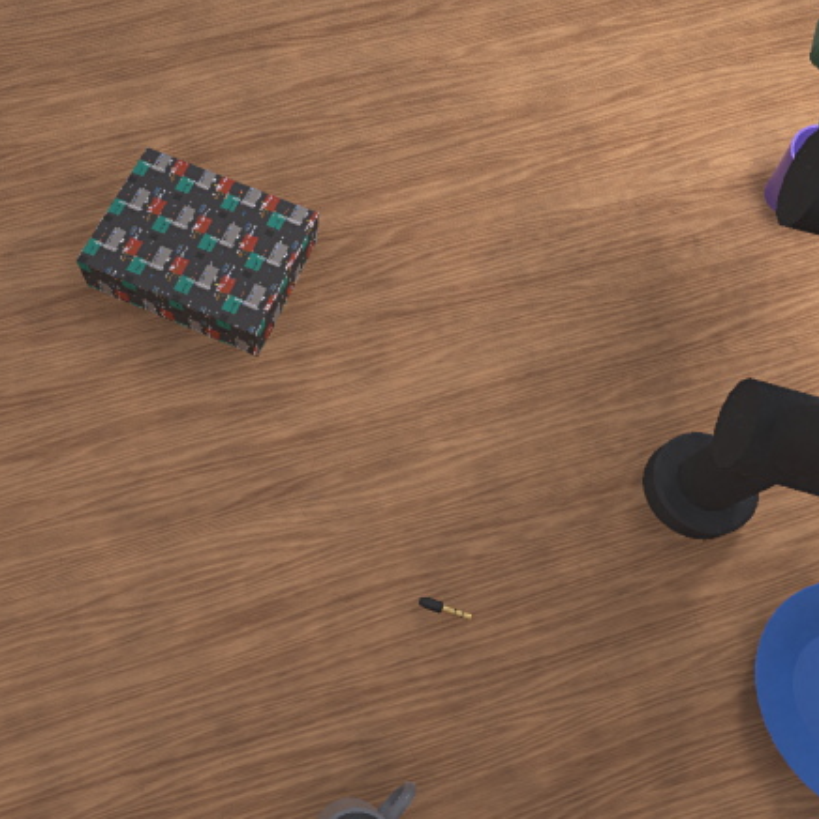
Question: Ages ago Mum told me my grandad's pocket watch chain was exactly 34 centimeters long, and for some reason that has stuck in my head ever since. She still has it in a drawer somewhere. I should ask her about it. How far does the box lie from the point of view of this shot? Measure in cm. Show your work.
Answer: True size ≈ 21.7 cm
Edges: (110, 210), (292, 286)
Size in the image = √((292 − 110)² + (286 − 210)²) = 197 px
Focal length ≈ 840 px
Depth = focal length × true size ÷ size in the image = 840 × 21.7 ÷ 197 = 92.5 cm
